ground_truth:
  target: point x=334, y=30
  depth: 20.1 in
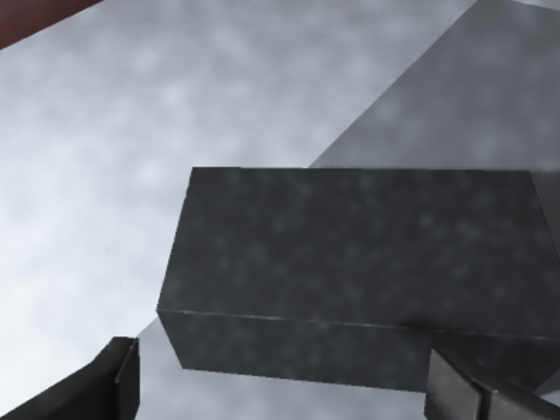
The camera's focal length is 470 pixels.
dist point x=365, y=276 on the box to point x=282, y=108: 9.4 in.
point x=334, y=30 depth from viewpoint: 20.1 in.
